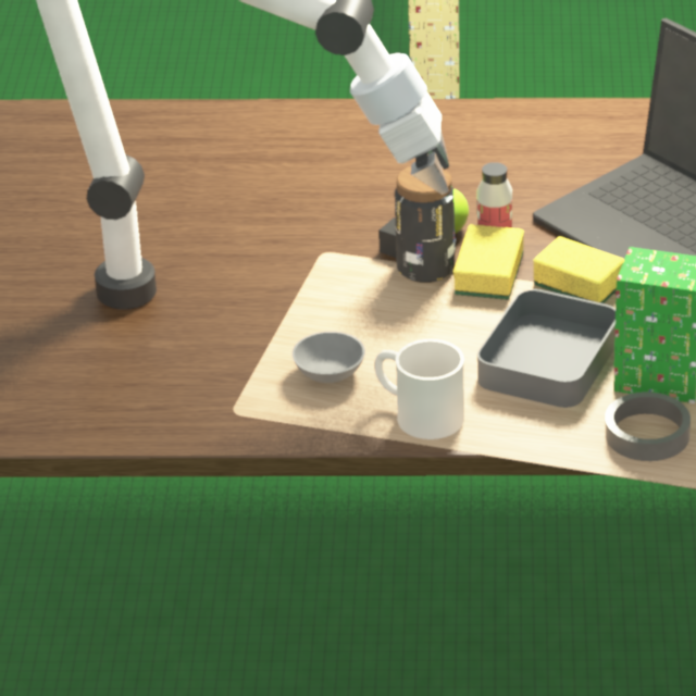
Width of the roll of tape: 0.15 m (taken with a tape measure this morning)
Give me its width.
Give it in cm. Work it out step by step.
Physical size = 15.0 cm, as given
There's nothing to calculate: the width is 15.0 cm.
